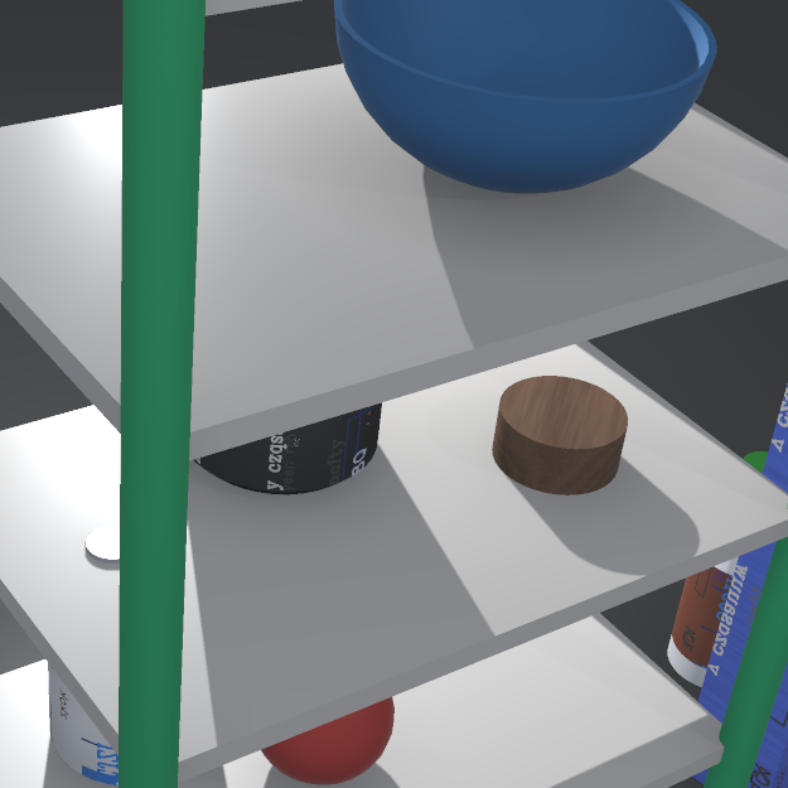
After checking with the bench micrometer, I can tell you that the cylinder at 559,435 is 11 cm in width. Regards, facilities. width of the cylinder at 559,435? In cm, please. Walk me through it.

Real size = 11.0 cm (from the question)
There's nothing to calculate: the width is 11.0 cm.
